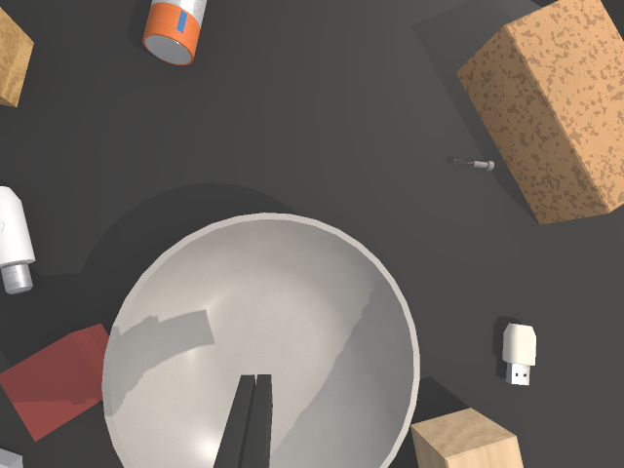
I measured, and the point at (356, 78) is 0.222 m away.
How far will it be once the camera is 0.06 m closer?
0.162 m
